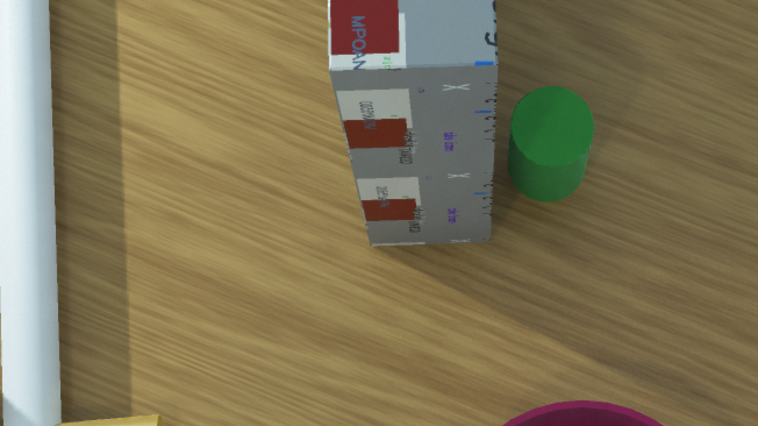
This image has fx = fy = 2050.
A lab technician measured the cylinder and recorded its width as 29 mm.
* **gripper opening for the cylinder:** 29 mm.
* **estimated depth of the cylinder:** 732 mm.
